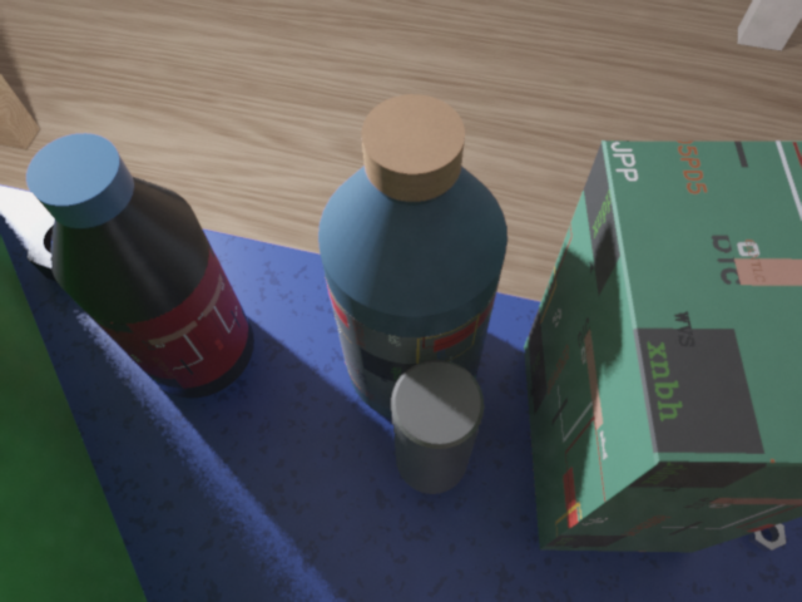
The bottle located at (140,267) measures 5.6 cm across.
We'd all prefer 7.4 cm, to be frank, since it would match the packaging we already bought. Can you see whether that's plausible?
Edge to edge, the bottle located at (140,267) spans 5.6 cm.
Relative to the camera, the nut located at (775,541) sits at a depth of 29 cm.
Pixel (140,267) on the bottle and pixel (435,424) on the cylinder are 12.1 cm apart.
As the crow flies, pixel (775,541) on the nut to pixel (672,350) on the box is 18.2 cm.
